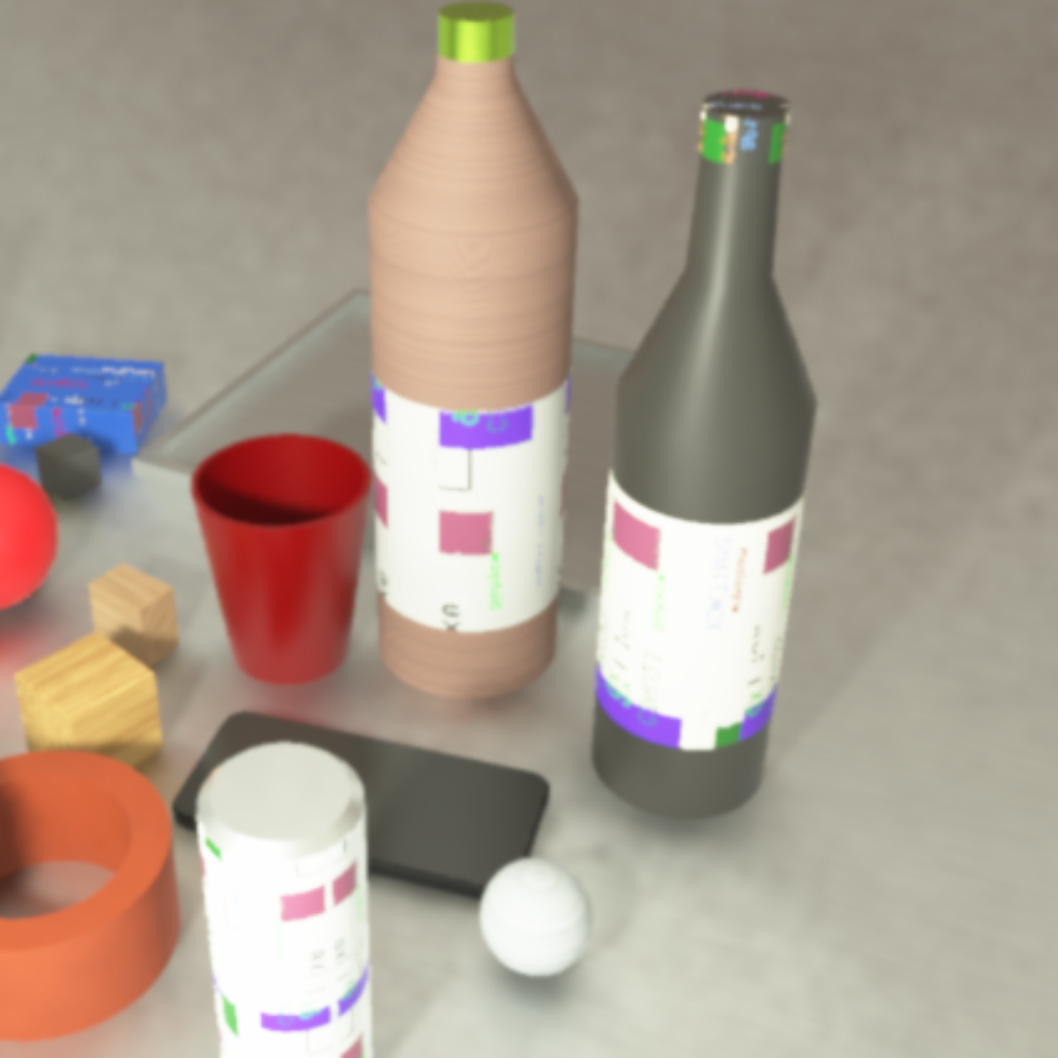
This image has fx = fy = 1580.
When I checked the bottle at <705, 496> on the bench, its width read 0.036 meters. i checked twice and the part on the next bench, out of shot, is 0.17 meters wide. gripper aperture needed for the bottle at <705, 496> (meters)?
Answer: 0.036 meters
